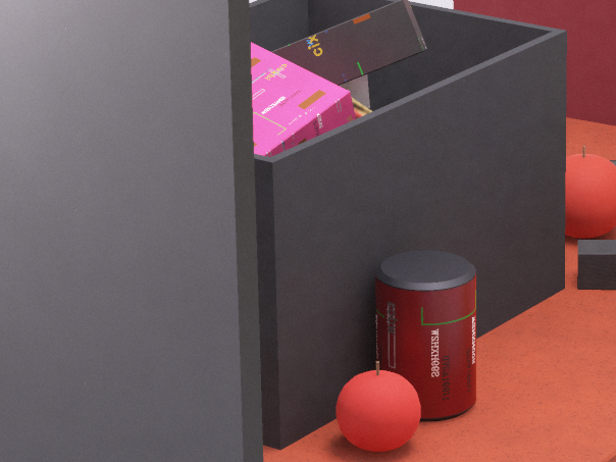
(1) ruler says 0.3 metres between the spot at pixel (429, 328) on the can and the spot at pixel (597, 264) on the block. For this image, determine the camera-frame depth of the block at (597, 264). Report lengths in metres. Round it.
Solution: 2.4 metres
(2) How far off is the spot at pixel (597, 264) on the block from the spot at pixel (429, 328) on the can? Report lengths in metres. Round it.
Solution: 0.3 metres
